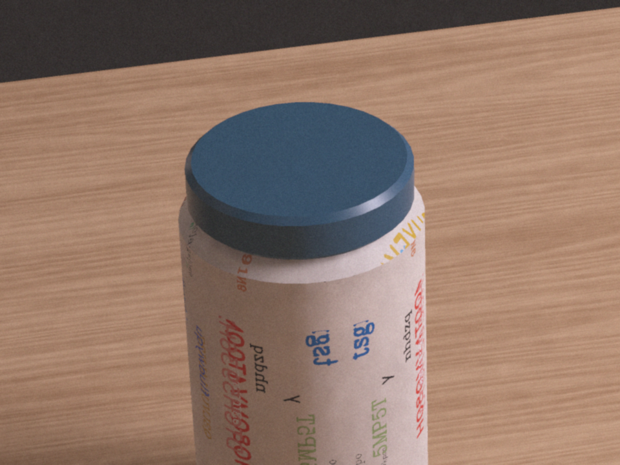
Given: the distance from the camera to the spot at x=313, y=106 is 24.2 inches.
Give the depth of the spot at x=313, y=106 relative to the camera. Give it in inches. That's given as 24.2 inches.
